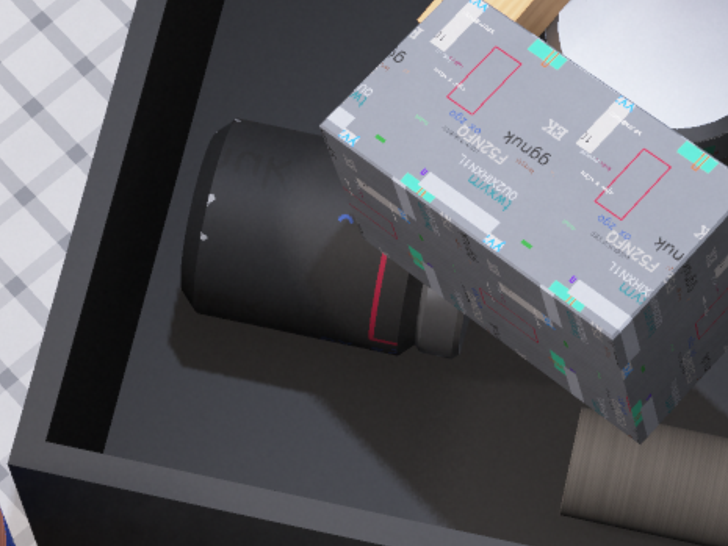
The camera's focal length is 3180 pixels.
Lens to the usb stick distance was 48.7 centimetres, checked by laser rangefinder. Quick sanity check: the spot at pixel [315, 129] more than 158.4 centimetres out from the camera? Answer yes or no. no
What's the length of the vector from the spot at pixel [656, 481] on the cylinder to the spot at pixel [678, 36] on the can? approx. 16.1 centimetres
